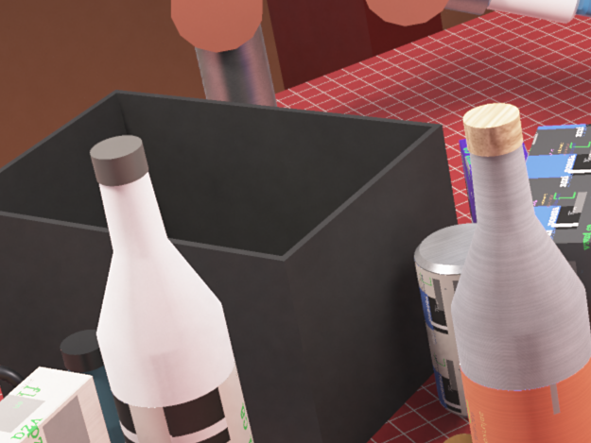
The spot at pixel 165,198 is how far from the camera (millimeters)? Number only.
1528
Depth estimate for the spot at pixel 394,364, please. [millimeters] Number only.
1325
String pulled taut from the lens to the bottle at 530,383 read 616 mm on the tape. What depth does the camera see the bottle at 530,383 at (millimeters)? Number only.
616
